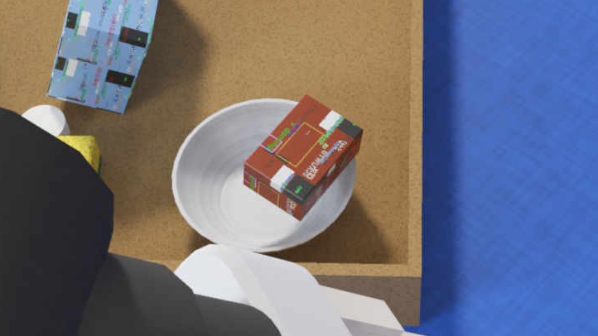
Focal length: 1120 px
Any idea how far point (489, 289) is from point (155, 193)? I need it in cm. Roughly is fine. 27cm.
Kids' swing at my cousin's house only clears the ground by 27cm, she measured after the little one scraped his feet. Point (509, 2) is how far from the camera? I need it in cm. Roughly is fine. 98cm.
